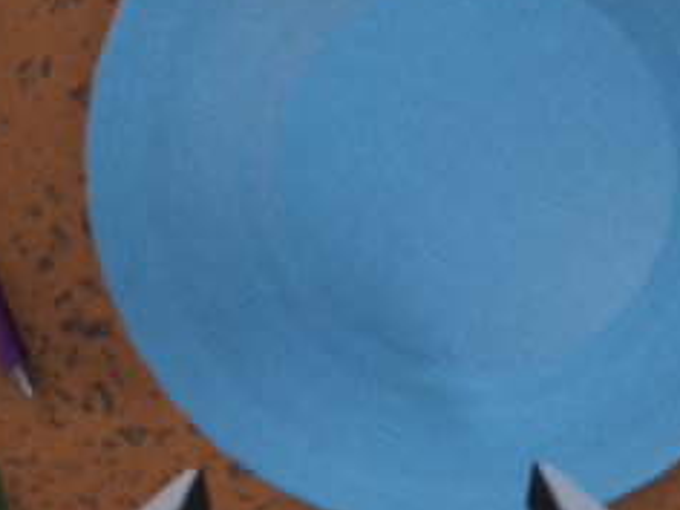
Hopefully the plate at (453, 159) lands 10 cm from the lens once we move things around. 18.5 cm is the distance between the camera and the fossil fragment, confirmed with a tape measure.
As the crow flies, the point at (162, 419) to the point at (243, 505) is 3.5 cm.
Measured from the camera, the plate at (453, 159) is 11 cm away.
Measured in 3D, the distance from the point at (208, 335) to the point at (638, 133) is 10.8 cm.
